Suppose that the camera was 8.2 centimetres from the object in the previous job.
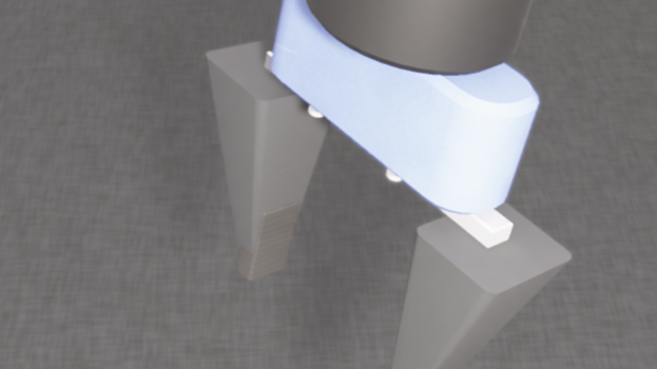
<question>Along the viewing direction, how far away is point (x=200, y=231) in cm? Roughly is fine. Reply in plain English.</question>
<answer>Along the camera's viewing axis, point (x=200, y=231) is 80 centimetres out.</answer>
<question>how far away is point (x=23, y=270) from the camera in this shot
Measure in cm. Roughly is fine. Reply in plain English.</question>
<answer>The camera is separated from point (x=23, y=270) by 78 centimetres.</answer>
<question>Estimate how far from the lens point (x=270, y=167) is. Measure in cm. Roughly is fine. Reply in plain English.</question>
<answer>In camera coordinates, point (x=270, y=167) has a depth of 37 centimetres.</answer>
